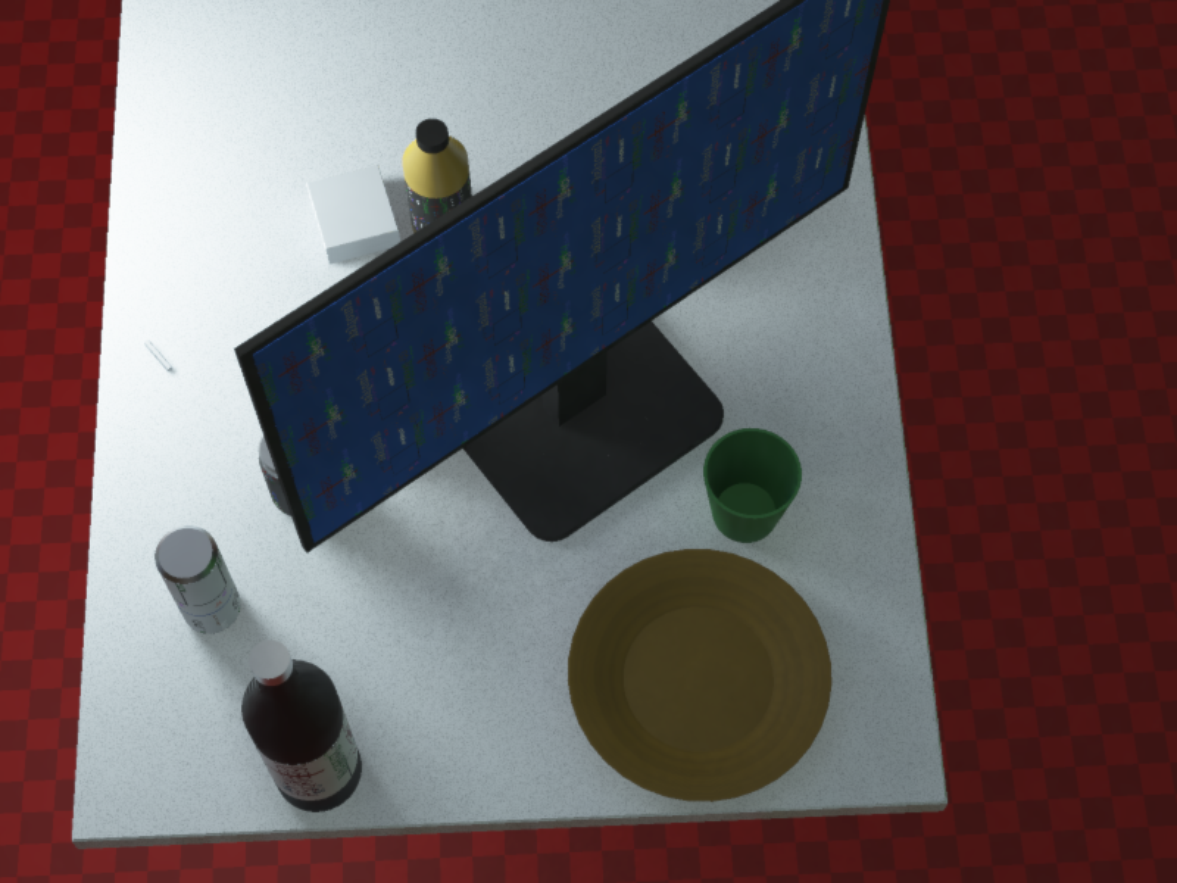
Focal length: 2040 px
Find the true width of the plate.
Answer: 0.23 metres
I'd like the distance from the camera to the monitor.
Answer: 1.65 metres
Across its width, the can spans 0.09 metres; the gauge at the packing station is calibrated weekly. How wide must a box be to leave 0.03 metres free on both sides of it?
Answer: 0.15 metres
